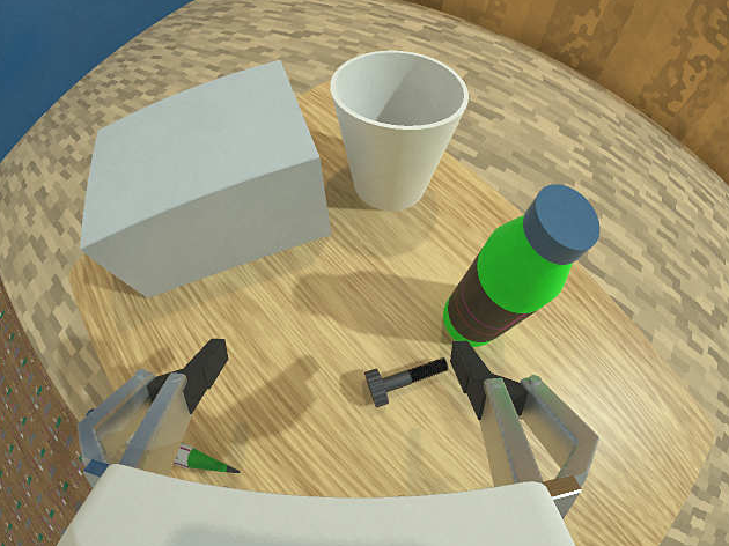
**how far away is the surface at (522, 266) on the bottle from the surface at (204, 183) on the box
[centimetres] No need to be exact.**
17

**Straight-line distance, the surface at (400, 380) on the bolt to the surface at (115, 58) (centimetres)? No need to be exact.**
66

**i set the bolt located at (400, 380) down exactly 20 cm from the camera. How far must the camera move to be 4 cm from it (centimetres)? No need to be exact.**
16

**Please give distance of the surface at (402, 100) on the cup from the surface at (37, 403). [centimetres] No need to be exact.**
162

